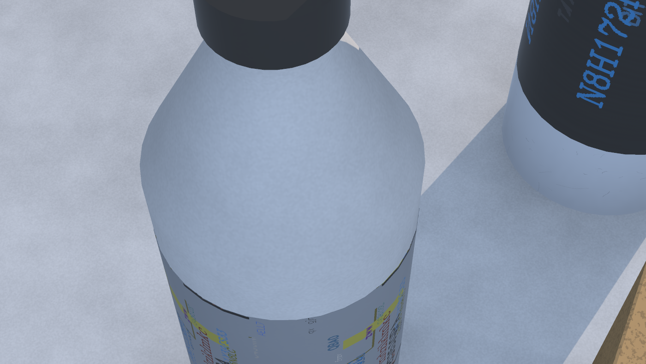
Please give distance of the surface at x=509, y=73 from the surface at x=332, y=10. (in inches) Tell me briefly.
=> My estimate is 10.2 inches.
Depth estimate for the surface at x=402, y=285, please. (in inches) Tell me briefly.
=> Close to 10 inches.
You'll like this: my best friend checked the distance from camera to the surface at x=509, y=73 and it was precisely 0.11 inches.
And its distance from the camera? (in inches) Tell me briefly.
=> That 0.11 inches doesn't fit this picture. I'd estimate 16.8 inches.
